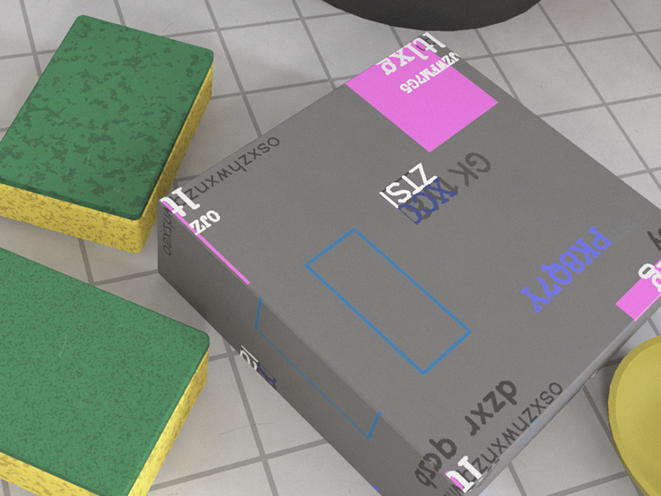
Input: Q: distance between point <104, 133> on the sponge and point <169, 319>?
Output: 0.101 m or so.
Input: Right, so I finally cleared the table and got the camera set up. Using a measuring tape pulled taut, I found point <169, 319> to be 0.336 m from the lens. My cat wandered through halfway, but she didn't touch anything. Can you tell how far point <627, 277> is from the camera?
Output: The depth is 0.356 m.
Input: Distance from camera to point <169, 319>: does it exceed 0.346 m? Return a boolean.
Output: false
